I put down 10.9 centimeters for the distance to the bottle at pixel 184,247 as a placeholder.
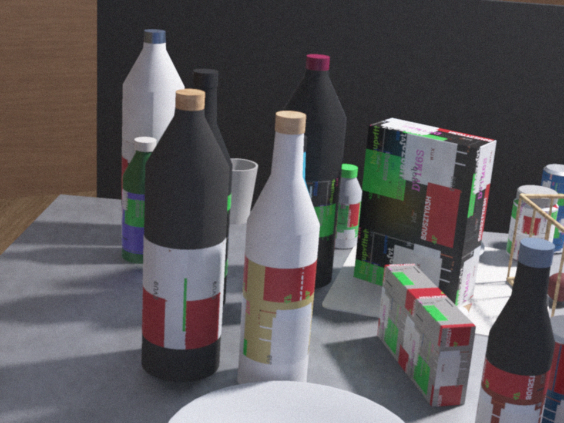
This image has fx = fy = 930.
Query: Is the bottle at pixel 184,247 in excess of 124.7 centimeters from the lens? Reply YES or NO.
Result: NO
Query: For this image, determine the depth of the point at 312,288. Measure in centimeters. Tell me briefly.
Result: Relative to the camera, the point at 312,288 sits at a depth of 97.8 centimeters.
